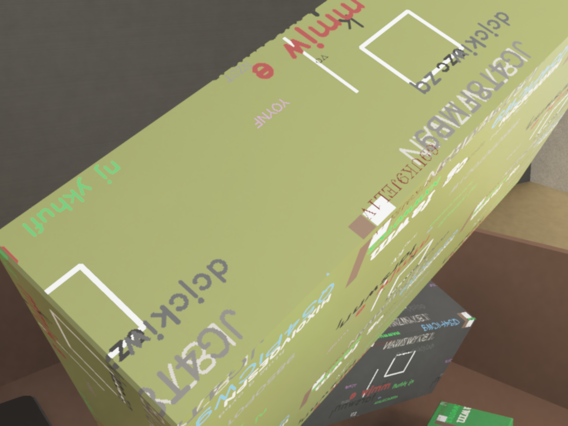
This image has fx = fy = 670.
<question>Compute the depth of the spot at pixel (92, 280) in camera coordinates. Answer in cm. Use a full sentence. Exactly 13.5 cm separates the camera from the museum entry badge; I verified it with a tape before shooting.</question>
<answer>The spot at pixel (92, 280) is at a depth of 13.5 centimeters.</answer>
